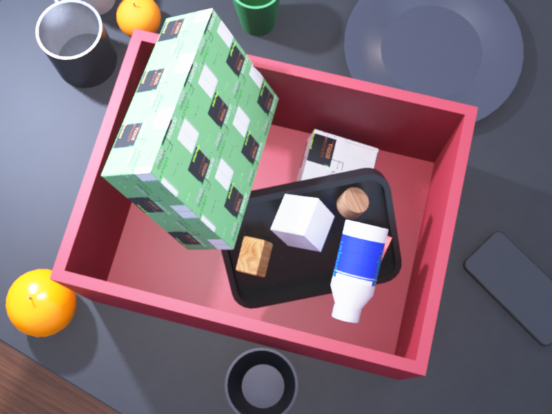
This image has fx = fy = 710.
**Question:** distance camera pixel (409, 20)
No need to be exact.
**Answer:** Around 101 centimeters.

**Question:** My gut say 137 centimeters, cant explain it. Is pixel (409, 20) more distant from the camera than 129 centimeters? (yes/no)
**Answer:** No.

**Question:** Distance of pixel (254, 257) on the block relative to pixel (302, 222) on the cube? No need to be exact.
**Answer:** Around 8 centimeters.

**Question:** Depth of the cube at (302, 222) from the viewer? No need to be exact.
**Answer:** Around 77 centimeters.

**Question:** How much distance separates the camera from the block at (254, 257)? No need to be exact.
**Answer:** Around 81 centimeters.

